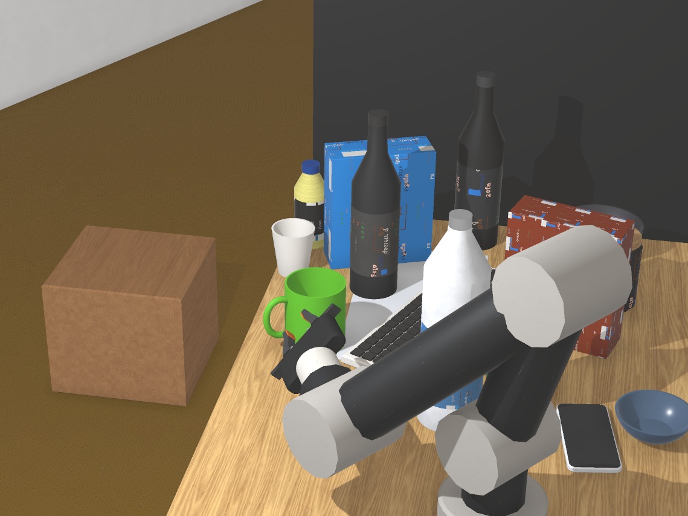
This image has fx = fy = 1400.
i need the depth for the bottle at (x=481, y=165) 2.27 meters
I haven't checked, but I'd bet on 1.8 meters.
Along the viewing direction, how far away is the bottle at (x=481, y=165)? 2.27 meters
